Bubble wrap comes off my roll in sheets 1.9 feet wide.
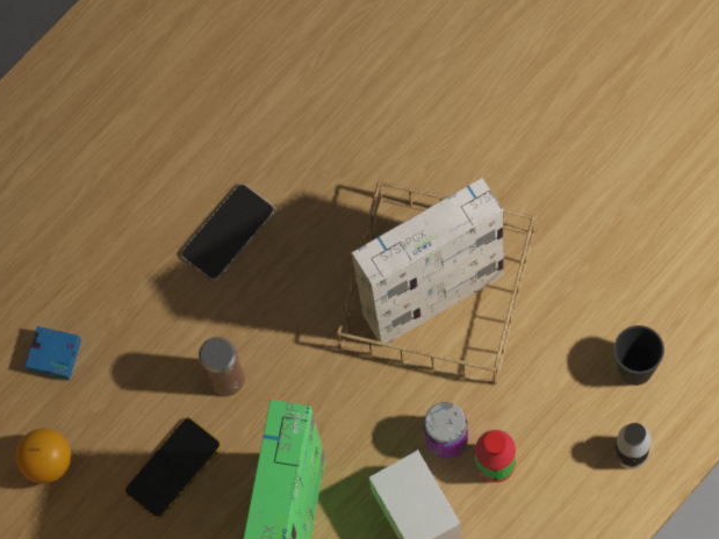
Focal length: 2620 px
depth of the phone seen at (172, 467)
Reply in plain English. The phone seen at (172, 467) has a depth from the camera of 12.3 feet.
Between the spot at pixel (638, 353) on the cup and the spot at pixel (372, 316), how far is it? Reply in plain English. From the spot at pixel (638, 353) on the cup to the spot at pixel (372, 316) it is 1.3 feet.
